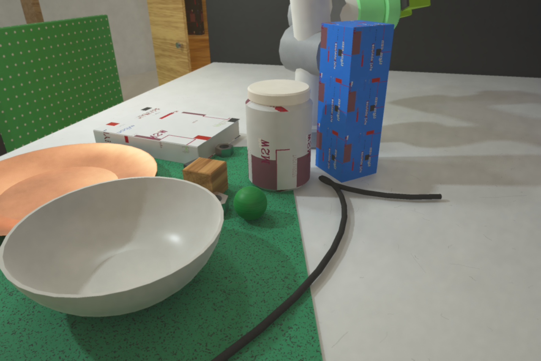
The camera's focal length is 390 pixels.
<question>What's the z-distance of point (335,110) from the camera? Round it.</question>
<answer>Its depth is about 53 centimeters.</answer>
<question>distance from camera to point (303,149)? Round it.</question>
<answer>It's roughly 51 centimeters from the lens.</answer>
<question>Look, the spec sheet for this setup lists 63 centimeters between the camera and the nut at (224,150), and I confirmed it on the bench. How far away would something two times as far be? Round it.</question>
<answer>It works out to 126 centimeters.</answer>
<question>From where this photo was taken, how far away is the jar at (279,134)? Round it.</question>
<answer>It's 49 centimeters away.</answer>
